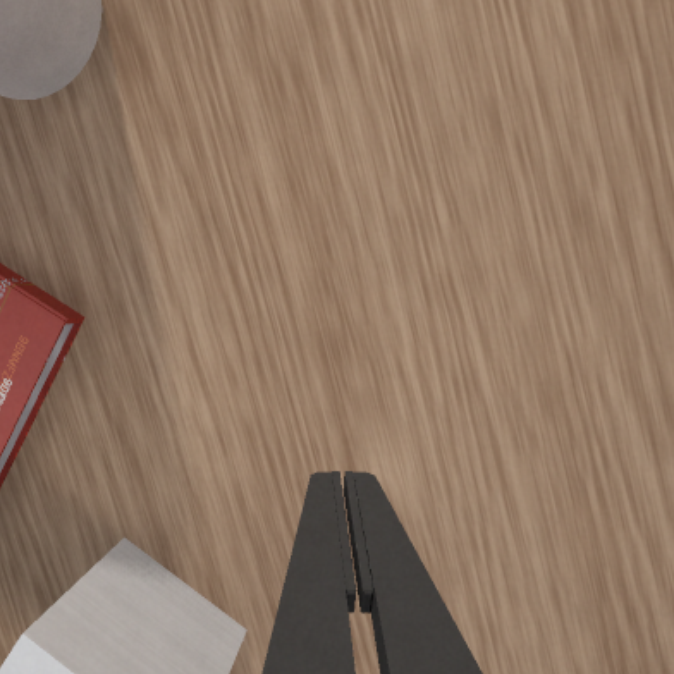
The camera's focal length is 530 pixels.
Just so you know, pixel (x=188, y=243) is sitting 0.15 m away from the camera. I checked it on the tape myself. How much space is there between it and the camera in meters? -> 0.15 m
